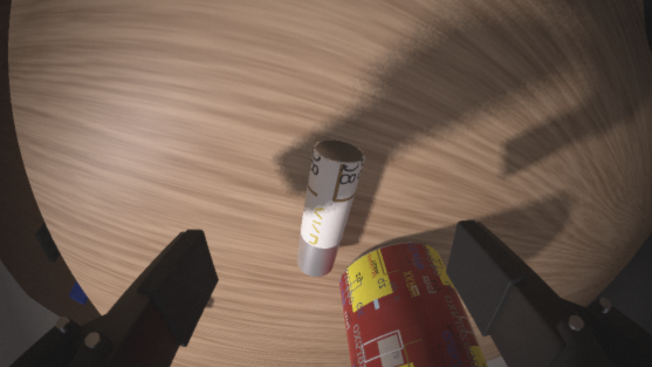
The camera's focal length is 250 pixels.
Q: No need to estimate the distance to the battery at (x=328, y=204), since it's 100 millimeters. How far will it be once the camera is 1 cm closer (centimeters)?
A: 9 cm
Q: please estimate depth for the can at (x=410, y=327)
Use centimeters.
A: about 9.9 cm
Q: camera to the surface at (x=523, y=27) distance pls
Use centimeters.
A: about 7.7 cm
